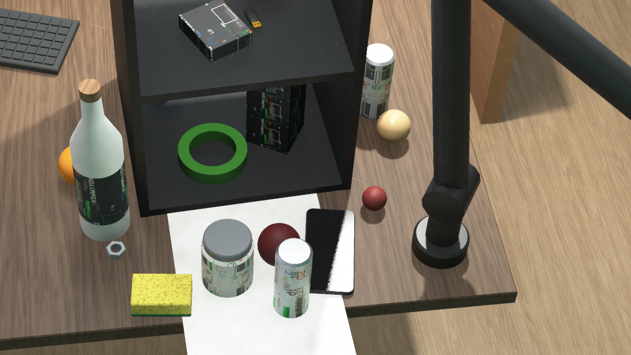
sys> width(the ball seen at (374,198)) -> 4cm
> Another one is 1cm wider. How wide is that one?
It works out to 5cm.
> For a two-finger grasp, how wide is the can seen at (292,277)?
5cm wide.
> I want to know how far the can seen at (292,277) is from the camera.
Depth: 182cm.
